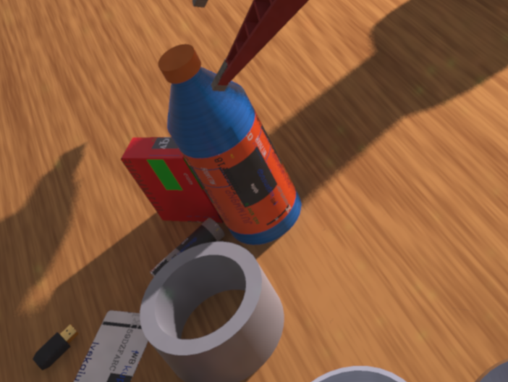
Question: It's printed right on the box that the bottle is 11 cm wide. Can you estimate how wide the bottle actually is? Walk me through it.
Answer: True span: about 11.0 cm (from the question)
Answer: 11.0 cm
